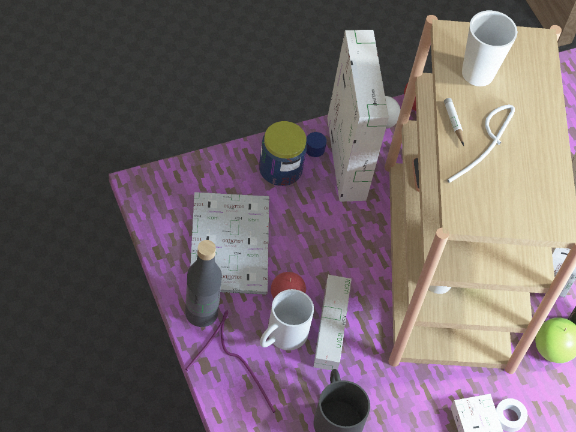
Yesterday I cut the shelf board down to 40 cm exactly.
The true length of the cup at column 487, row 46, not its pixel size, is 12 cm.
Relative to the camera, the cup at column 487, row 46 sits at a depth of 195 cm.
